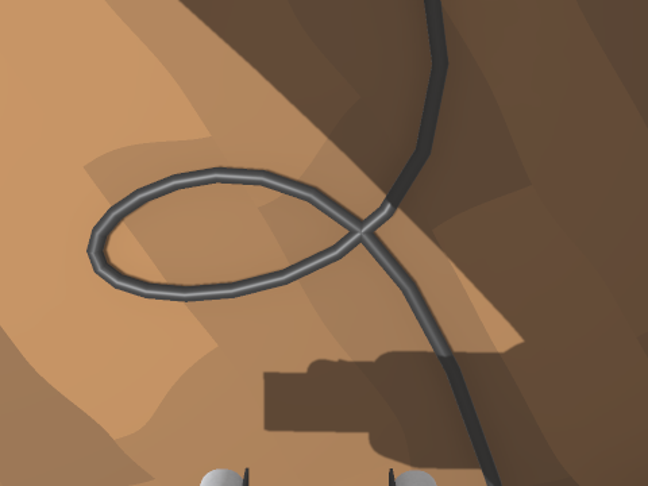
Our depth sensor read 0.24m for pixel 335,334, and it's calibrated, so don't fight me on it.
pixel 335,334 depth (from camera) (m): 0.24
